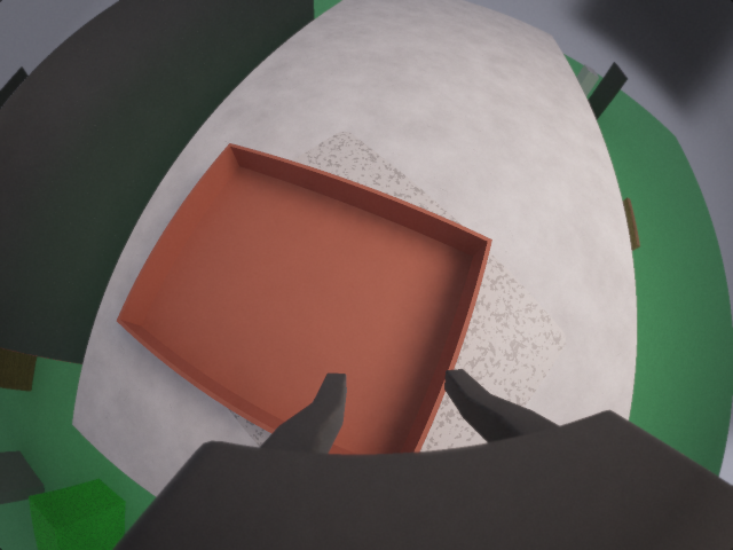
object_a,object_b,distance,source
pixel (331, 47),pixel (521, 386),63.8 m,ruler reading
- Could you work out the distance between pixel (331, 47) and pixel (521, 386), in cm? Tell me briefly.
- About 63.8 cm, going by the photo. Is 63.8 m a typo?
